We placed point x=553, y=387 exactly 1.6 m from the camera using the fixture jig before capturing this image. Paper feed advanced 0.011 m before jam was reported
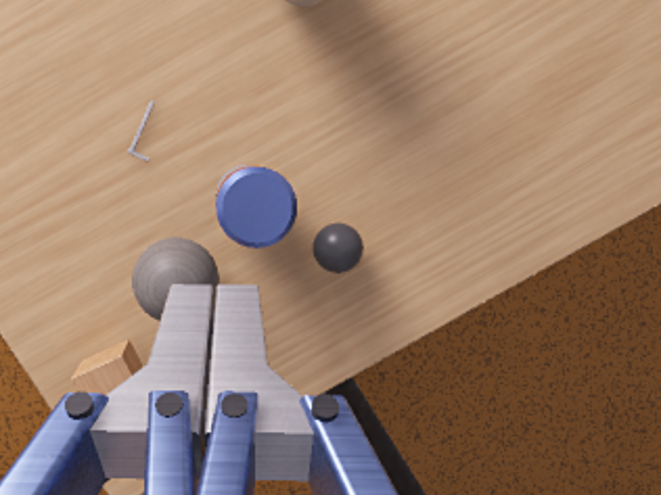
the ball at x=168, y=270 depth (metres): 0.44
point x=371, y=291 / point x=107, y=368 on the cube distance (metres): 0.23
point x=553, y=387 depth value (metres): 1.6
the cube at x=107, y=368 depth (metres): 0.46
